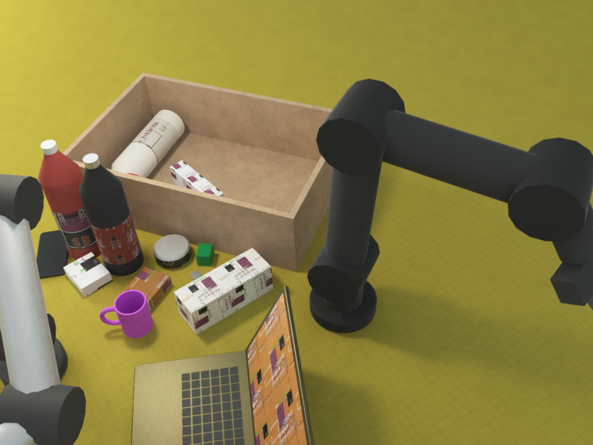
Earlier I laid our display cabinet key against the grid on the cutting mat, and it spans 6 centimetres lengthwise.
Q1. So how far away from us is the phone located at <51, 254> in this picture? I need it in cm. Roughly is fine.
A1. About 152 centimetres

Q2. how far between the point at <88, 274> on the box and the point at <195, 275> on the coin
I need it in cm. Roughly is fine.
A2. About 24 centimetres

